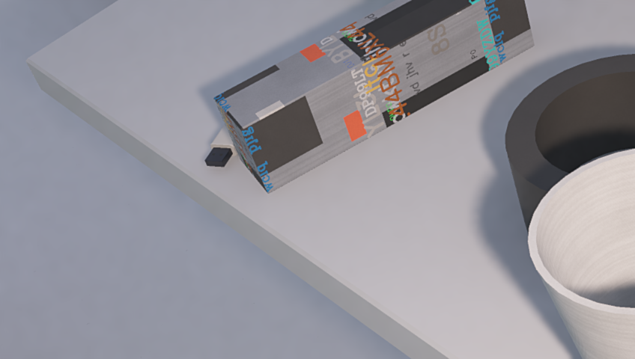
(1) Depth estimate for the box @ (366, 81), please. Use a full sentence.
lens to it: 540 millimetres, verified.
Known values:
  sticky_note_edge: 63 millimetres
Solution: Relative to the camera, the box @ (366, 81) sits at a depth of 540 millimetres.
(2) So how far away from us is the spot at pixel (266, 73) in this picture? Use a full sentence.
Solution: The spot at pixel (266, 73) is at a depth of 551 millimetres.
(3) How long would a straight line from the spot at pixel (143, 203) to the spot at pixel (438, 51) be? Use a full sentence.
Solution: As the crow flies, the spot at pixel (143, 203) to the spot at pixel (438, 51) is 1025 millimetres.
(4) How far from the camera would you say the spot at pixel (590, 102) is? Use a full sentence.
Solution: The spot at pixel (590, 102) is at a depth of 484 millimetres.
